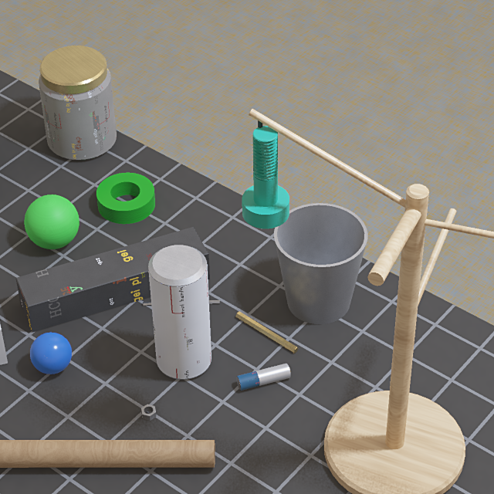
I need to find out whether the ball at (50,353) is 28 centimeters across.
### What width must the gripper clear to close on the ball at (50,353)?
4 centimeters.

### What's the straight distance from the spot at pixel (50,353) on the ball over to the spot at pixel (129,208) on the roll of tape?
23 centimeters.

